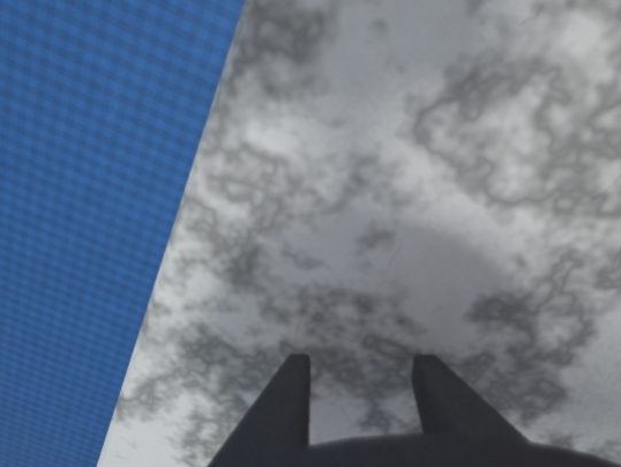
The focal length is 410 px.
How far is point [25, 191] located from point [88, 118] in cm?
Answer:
27.2 centimetres
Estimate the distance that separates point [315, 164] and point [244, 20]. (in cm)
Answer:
2.9 centimetres
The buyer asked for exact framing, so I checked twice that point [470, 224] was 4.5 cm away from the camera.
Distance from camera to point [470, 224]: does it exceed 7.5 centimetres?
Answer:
no
